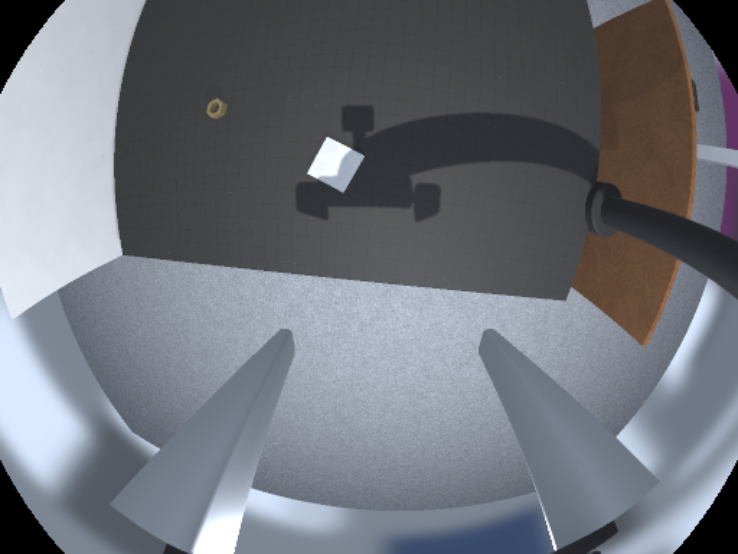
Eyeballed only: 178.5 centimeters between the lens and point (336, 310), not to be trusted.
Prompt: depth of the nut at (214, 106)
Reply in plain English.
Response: 25.9 centimeters.

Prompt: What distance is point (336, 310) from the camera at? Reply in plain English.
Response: About 144.8 centimeters from the camera.

